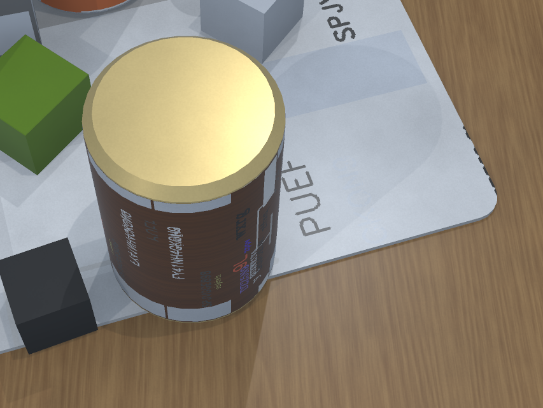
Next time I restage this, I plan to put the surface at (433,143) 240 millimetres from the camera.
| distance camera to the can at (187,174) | 359 millimetres |
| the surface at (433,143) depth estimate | 502 millimetres |
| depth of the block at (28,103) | 465 millimetres |
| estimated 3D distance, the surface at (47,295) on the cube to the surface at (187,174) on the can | 99 millimetres |
